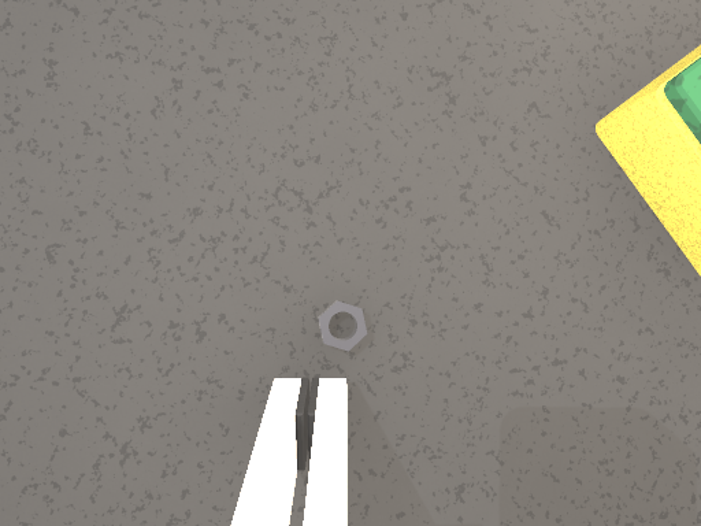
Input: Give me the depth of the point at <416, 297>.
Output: It's roughly 0.16 m from the lens.
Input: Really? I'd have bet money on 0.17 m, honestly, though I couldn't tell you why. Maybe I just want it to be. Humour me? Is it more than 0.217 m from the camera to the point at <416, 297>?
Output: No.
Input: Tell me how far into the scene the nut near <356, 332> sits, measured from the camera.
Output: I'd say 0.15 m.
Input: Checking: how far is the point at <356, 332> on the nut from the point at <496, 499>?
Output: approx 0.067 m
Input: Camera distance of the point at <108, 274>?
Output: 0.151 m, roughly.
